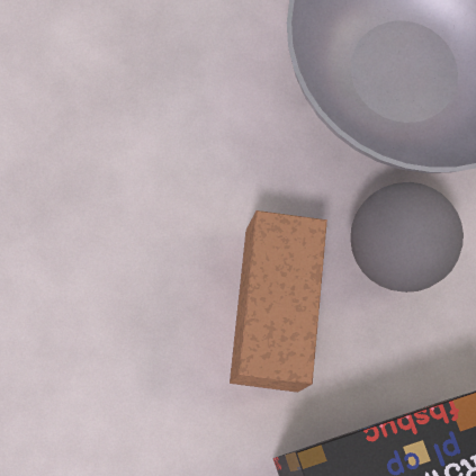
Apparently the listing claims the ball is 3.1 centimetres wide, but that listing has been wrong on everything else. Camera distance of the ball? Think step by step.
Real span ≈ 6.4 cm
Edge pixels: (367, 276), (445, 198)
Apparent span = √((445 - 367)² + (276 - 198)²) = 110 px
Focal length ≈ 1050 px
Depth = focal length × real span / apparent span = 1050 × 6.4 / 110 = 61.1 cm
